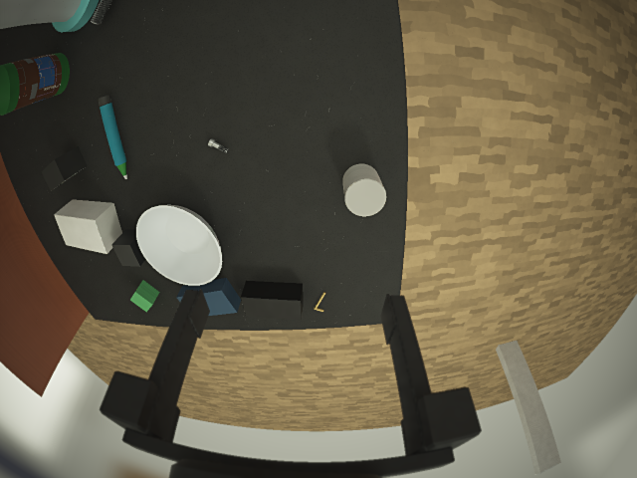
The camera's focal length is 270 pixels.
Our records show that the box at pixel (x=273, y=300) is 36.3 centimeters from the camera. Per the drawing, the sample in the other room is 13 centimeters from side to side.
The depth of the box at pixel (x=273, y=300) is 36.3 centimeters.
